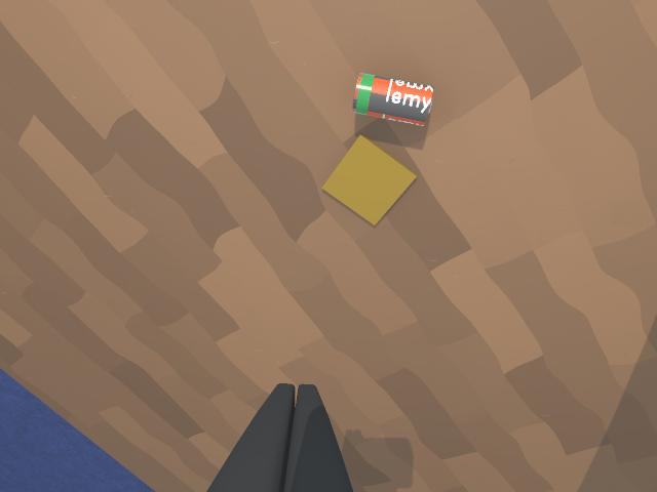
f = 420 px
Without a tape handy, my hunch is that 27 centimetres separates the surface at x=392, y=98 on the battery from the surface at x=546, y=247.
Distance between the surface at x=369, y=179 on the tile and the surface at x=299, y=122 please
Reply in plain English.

6.9 centimetres

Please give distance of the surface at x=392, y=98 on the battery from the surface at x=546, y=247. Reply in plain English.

It's about 17.2 centimetres.

